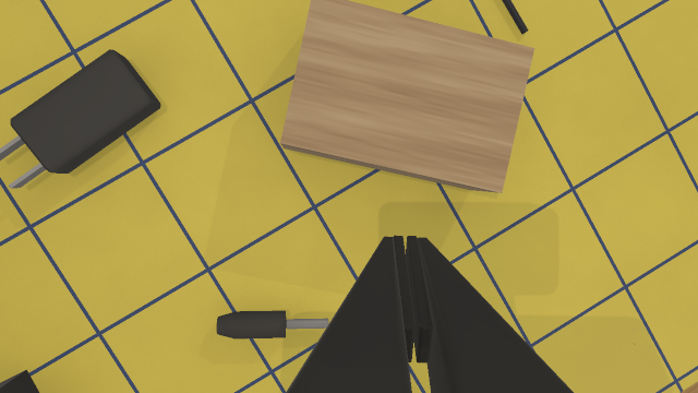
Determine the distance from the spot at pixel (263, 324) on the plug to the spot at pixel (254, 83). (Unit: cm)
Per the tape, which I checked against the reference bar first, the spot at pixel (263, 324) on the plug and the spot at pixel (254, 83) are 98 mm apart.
9.8 cm
